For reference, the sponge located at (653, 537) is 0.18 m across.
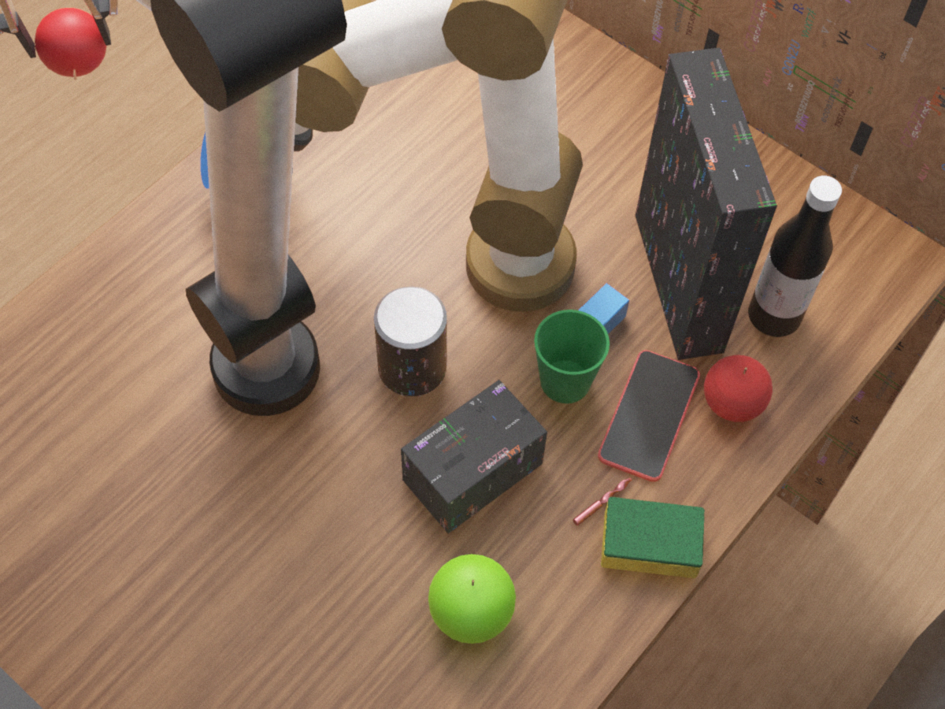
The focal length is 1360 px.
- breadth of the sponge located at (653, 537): 0.18 m
